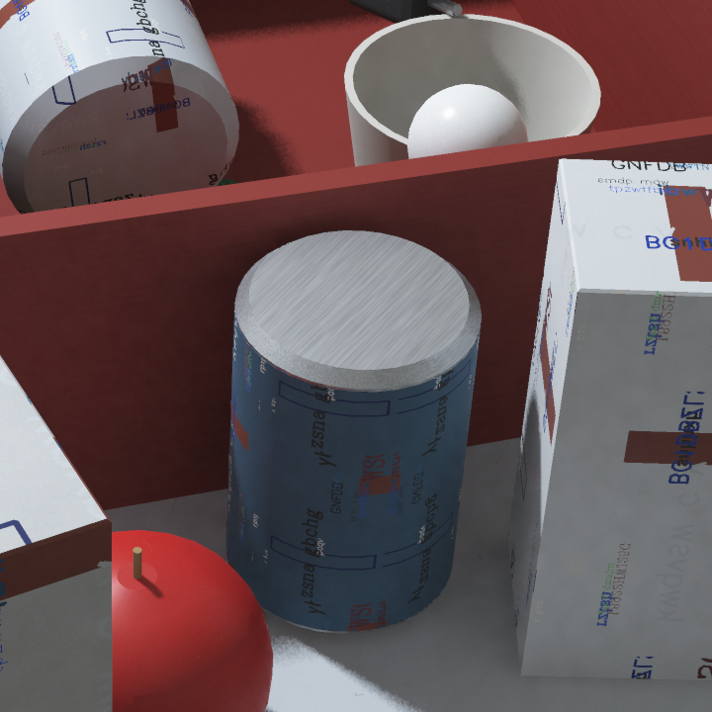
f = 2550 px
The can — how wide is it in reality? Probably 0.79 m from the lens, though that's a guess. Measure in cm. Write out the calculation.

Distance ≈ 77.9 cm
Edges: (230, 419), (465, 445)
Size in pixels = √((465 − 230)² + (445 − 419)²) = 236 px
Actual size = distance × size in pixels / focal length = 77.9 × 236 / 2550 = 7.2 cm
